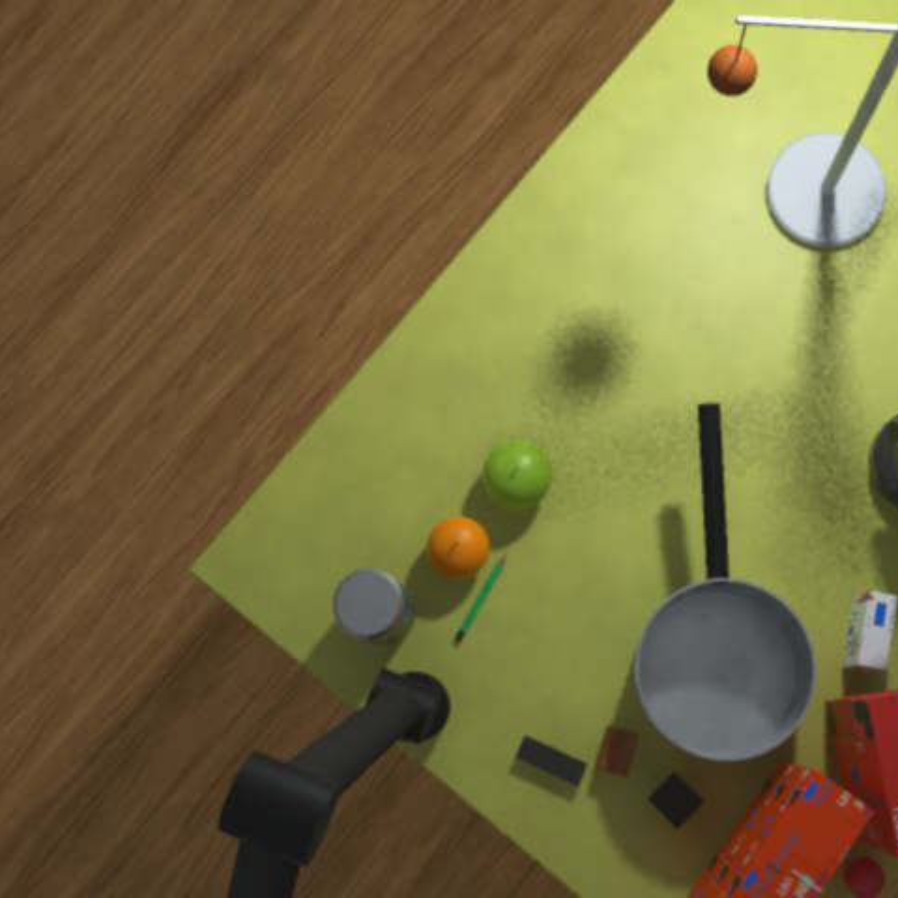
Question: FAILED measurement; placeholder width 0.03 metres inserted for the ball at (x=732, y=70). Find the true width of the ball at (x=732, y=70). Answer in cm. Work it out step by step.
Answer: Distance ≈ 121.1 cm
Edge pixels: (708, 71), (756, 71)
Size in pixels = 756 - 708 = 48 px
Focal length ≈ 1440 px
Physical size = distance × size in pixels / focal length = 121.1 × 48 / 1440 = 4.0 cm
